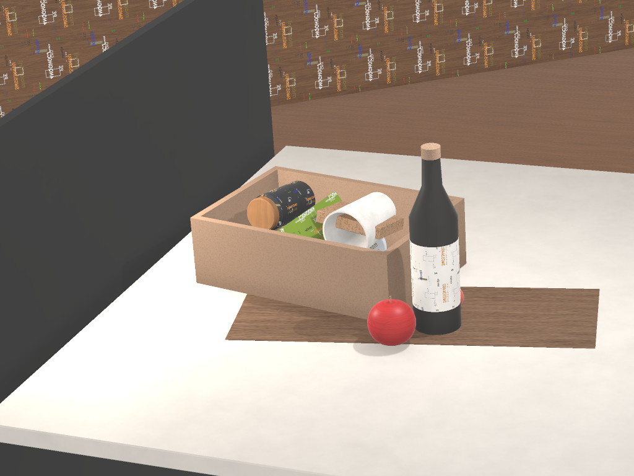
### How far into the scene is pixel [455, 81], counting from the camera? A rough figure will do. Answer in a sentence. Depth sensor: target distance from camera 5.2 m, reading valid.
Seen from the camera, pixel [455, 81] lies at a depth of 5.2 m.

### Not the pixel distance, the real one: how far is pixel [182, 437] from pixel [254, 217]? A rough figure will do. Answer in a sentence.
Measured point to point, pixel [182, 437] and pixel [254, 217] are 0.5 m apart.

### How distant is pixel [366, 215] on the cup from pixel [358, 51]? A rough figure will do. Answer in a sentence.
Measured in 3D, the distance from pixel [366, 215] on the cup to pixel [358, 51] is 2.7 m.

